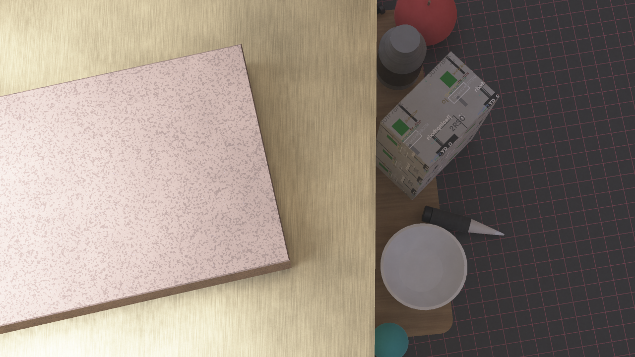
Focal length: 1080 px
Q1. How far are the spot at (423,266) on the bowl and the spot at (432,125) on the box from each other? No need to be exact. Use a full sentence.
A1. Taking depth into account, the spot at (423,266) on the bowl and the spot at (432,125) on the box are 21 cm apart.

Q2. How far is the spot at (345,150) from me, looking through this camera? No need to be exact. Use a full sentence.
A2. The camera depth at the spot at (345,150) is 73 cm.

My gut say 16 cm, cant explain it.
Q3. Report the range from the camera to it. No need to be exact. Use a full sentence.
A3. The camera is separated from the spot at (345,150) by 73 cm.

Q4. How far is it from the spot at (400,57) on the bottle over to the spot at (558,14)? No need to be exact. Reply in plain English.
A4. Straight-line distance, the spot at (400,57) on the bottle to the spot at (558,14): 22 cm.

